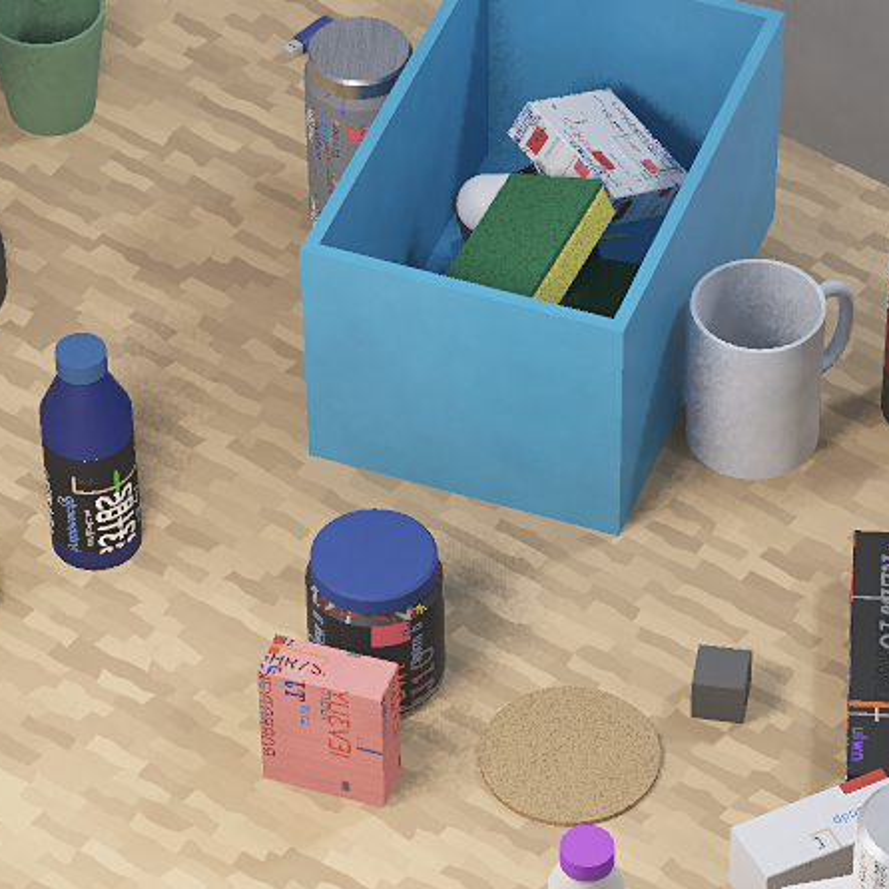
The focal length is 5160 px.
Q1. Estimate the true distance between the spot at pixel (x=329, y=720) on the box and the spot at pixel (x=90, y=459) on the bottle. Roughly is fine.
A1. About 23cm

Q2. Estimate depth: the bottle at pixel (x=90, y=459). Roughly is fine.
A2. About 300cm

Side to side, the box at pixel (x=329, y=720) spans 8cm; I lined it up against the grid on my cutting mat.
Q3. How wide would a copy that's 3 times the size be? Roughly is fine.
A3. 24cm

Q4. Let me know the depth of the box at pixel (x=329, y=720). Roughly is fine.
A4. About 287cm

